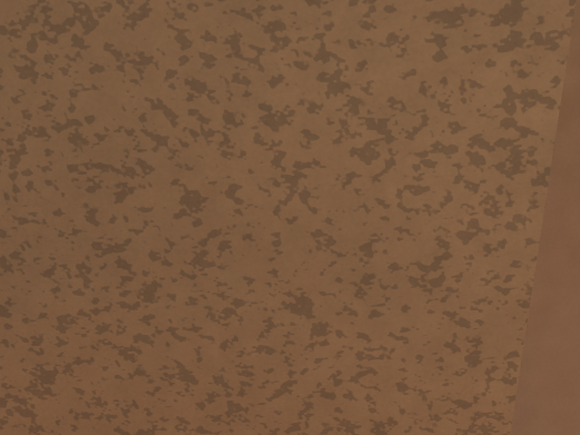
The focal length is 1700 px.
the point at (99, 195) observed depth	0.246 metres
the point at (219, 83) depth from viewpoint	0.231 metres
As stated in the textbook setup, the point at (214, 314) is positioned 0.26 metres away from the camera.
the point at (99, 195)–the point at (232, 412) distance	0.05 metres
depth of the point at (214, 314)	0.26 metres
